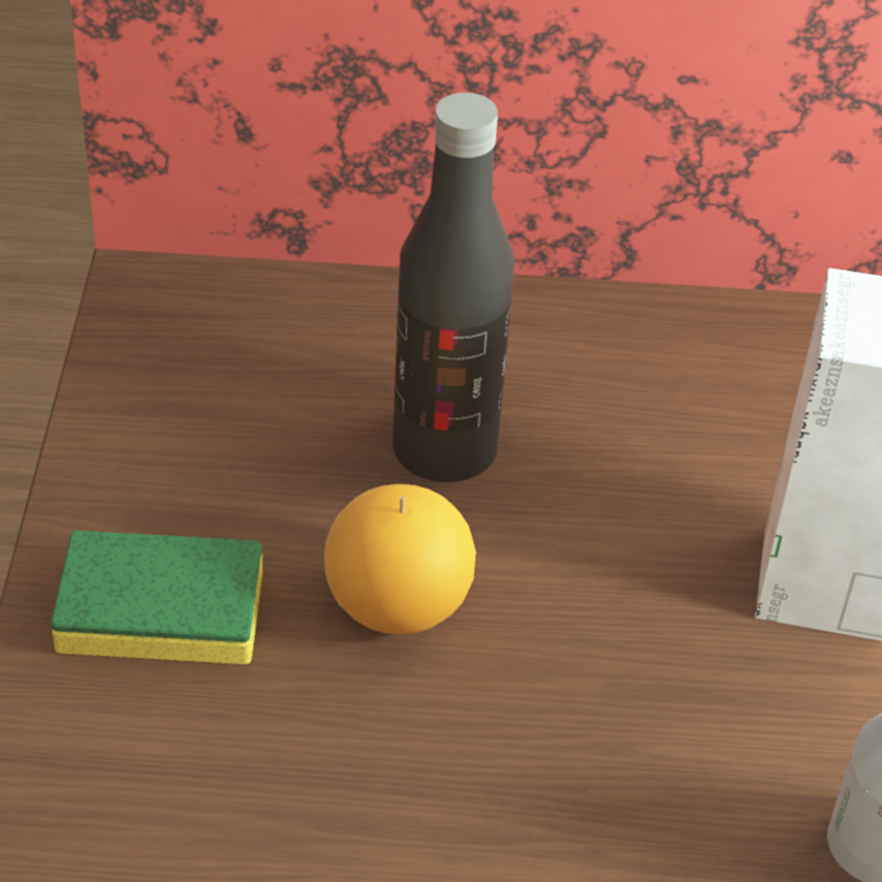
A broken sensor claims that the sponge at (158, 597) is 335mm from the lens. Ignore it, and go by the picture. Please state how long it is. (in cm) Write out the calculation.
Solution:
Distance ≈ 101.1 cm
Edges: (57, 590), (257, 602)
Apparent size = √((257 - 57)² + (602 - 590)²) = 200 px
Focal length ≈ 1980 px
Physical size = distance × apparent size / focal length = 101.1 × 200 / 1980 = 10.2 cm
